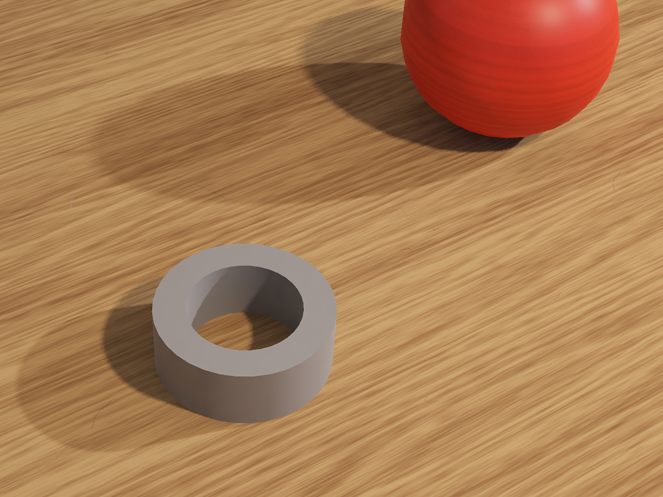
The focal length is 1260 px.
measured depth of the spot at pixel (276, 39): 18.5 inches
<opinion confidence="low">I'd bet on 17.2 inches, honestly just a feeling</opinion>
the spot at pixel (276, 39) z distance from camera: 18.5 inches
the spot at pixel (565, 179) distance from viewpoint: 16.5 inches
